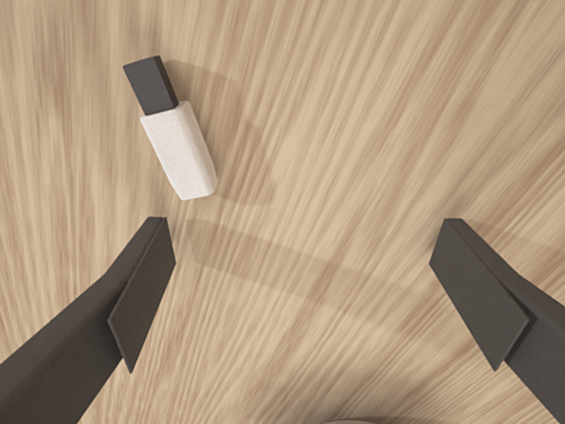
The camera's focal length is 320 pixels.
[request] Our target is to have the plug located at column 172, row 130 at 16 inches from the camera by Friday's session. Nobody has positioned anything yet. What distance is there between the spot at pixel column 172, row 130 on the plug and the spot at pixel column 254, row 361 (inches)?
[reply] 5 inches.
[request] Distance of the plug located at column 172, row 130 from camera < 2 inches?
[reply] No.
